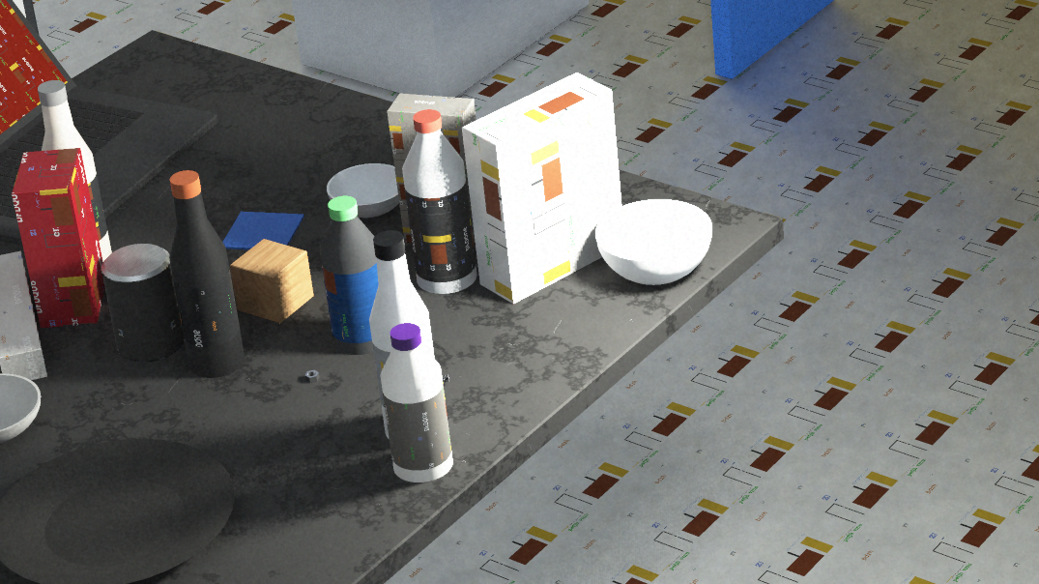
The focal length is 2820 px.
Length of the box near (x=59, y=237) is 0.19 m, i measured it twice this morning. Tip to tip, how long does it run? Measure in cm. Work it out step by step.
Actual size = 19.0 cm (as stated)
So the length is 19.0 cm.
